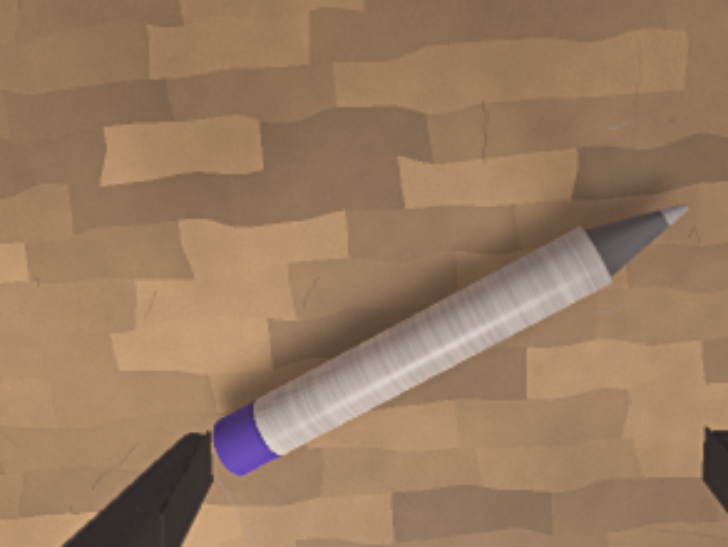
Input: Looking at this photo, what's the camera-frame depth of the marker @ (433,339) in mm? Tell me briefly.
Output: It's roughly 202 mm from the lens.
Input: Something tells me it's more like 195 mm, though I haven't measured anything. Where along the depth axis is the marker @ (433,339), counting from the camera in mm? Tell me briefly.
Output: About 202 mm.
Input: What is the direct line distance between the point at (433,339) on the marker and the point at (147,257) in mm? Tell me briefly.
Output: Straight line: 87 mm.
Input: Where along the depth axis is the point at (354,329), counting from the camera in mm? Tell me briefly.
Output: Depth: 222 mm.
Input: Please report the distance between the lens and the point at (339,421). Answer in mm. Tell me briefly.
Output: About 212 mm from the camera.
